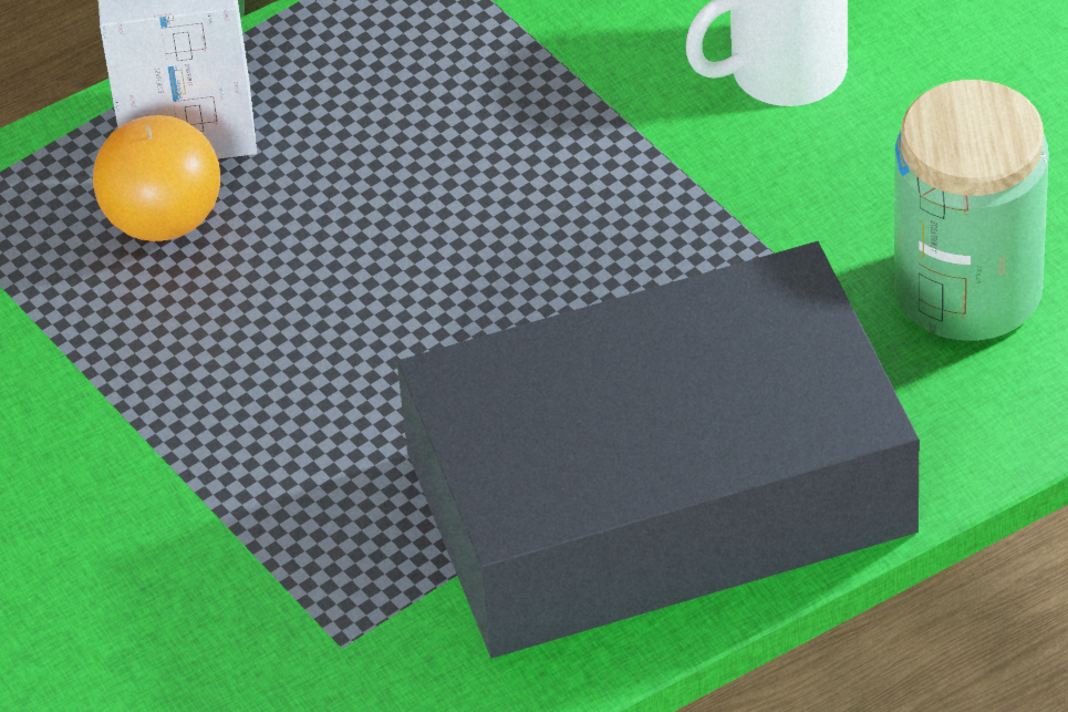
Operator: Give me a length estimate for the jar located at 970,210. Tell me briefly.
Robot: The true length of the jar located at 970,210, not its pixel size, is 16 centimetres.
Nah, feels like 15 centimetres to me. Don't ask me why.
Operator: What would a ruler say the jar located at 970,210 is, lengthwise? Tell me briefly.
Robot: The overall length of the jar located at 970,210 works out to 16 centimetres.
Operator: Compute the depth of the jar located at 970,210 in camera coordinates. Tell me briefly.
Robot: Relative to the camera, the jar located at 970,210 sits at a depth of 263 centimetres.
